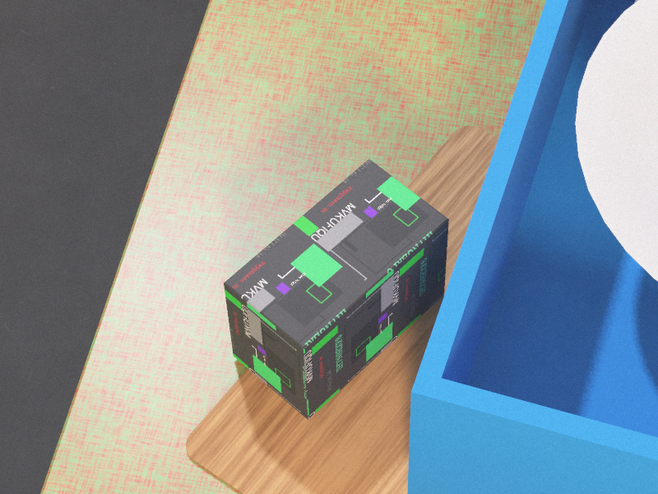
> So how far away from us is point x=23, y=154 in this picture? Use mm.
1943 mm.
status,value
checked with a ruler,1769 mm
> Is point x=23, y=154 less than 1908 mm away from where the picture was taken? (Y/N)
Y.
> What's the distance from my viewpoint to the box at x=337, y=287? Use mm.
862 mm.
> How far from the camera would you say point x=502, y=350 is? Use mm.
921 mm.
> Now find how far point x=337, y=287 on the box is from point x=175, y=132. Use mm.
196 mm.
